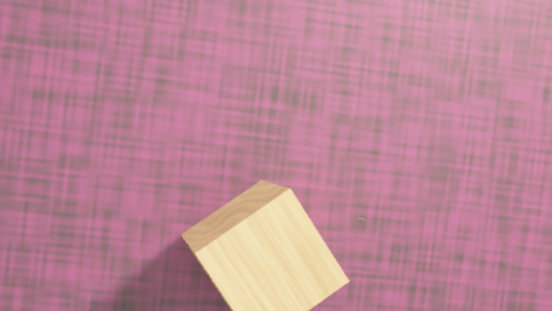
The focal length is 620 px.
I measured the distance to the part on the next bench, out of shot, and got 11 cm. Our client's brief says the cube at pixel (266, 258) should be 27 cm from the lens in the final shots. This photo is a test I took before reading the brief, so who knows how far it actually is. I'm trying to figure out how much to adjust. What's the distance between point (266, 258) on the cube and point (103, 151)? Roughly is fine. 11 cm
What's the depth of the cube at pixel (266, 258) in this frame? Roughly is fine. 31 cm
